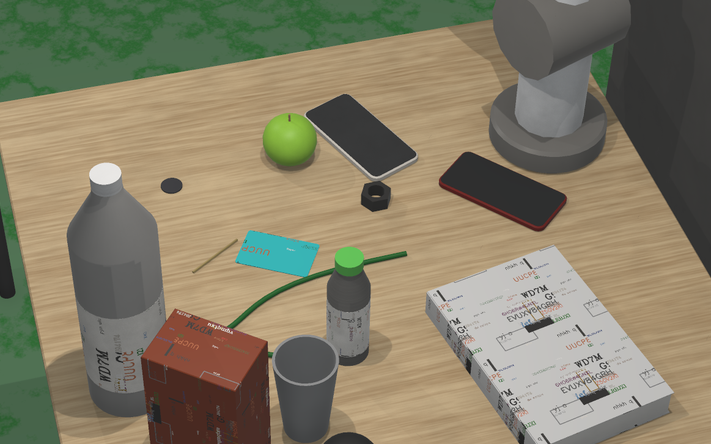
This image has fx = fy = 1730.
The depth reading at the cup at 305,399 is 1.73 m.
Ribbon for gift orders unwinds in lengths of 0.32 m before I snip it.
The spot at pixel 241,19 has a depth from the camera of 3.59 m.
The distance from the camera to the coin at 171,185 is 2.05 m.
